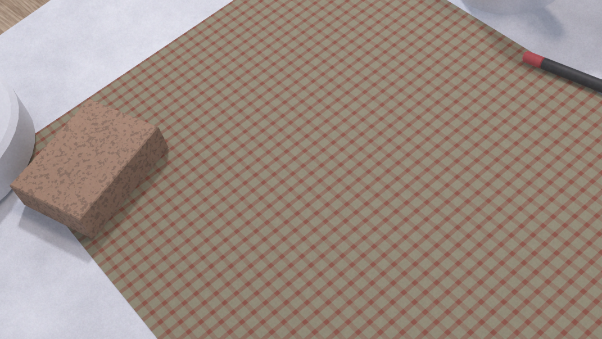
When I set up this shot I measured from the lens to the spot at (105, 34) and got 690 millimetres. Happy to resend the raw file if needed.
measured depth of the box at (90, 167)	573 millimetres.
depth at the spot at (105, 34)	690 millimetres.
